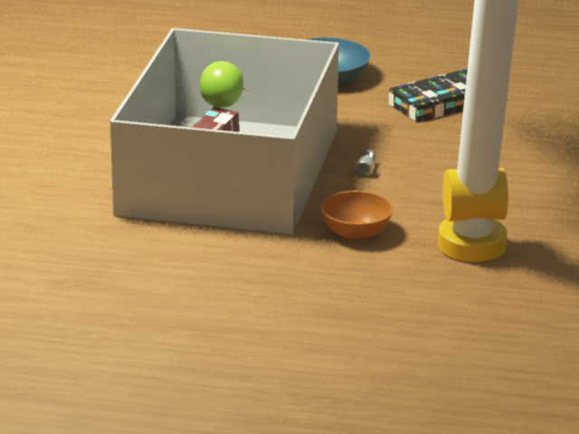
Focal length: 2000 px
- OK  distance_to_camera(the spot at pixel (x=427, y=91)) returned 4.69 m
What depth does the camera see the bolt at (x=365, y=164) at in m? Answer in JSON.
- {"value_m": 4.37}
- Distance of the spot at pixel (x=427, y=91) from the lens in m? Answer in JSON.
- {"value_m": 4.69}
